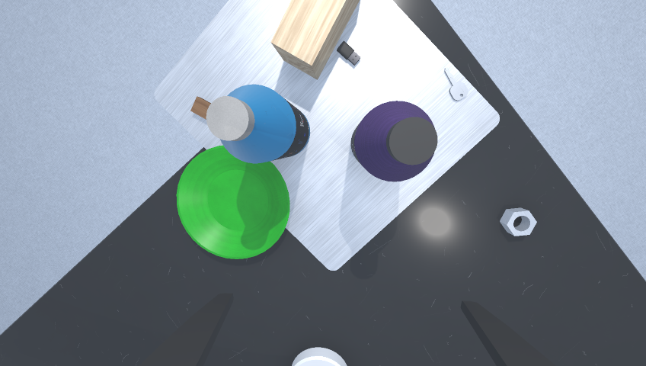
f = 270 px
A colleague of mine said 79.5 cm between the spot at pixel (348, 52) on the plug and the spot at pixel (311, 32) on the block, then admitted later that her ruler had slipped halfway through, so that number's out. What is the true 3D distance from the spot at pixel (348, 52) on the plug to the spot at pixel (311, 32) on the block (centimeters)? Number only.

6.9

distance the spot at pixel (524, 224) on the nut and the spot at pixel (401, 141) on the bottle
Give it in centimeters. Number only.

29.8

